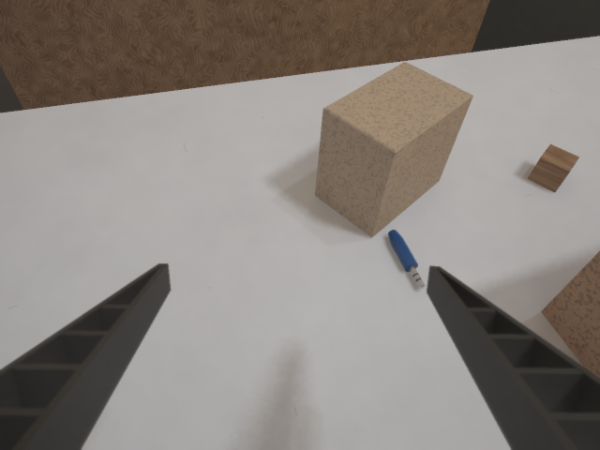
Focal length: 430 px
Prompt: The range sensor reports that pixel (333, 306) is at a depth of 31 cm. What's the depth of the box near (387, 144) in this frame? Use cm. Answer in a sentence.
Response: The box near (387, 144) sits 28 cm from the camera.

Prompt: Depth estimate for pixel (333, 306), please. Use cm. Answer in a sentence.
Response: The range from the camera to pixel (333, 306) is 31 cm.

